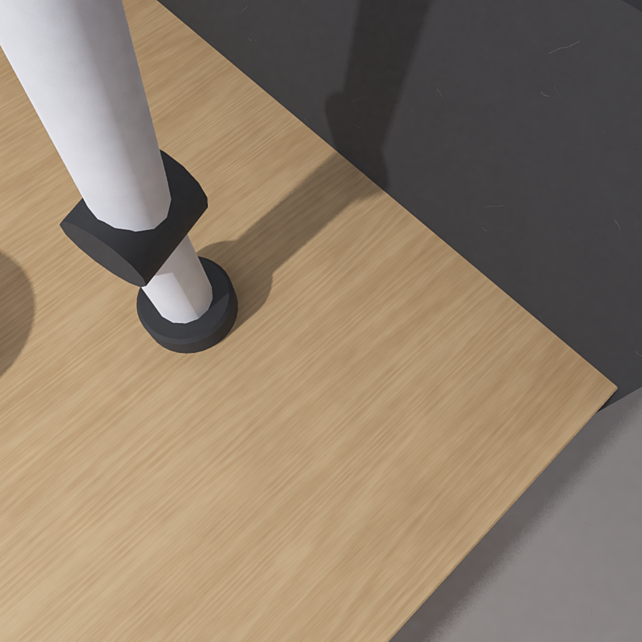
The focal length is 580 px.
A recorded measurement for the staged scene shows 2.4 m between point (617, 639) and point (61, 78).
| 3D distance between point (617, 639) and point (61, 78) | 2.4 m |
